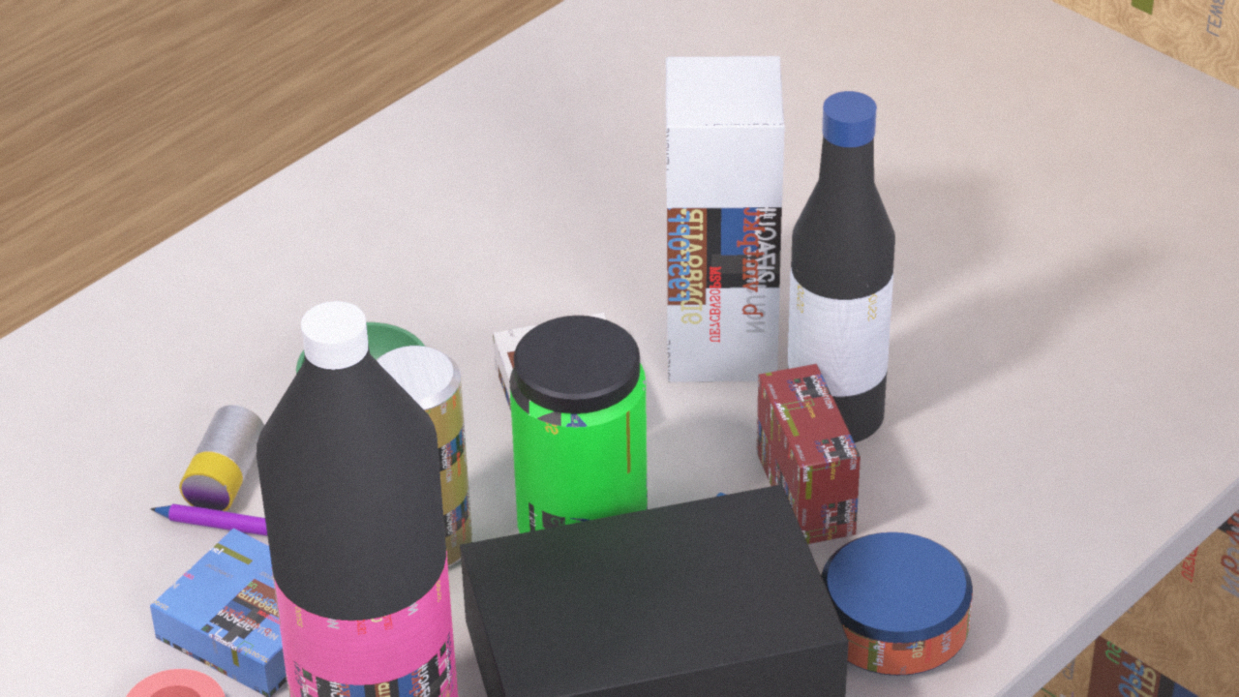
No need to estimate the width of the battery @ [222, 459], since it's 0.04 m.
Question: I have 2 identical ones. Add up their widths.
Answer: 0.08 m

